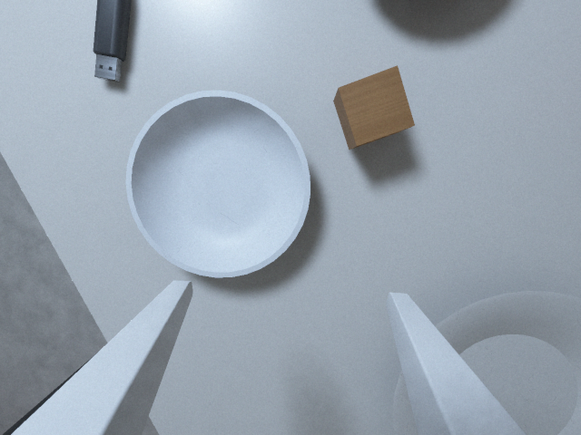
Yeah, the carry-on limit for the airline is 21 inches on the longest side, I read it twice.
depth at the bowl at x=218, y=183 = 7.1 inches
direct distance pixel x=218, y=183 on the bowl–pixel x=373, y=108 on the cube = 3.6 inches
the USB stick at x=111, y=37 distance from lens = 6.5 inches
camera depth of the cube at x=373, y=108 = 5.8 inches
